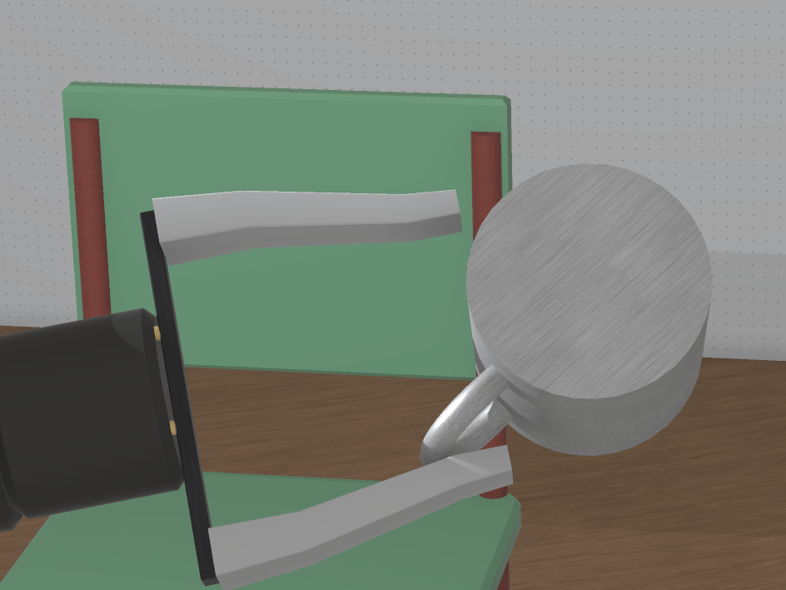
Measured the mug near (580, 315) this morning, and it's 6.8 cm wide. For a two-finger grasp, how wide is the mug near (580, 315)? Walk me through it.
Physical span ≈ 6.8 cm (your figure)
There's nothing to calculate: the width is 6.8 cm.
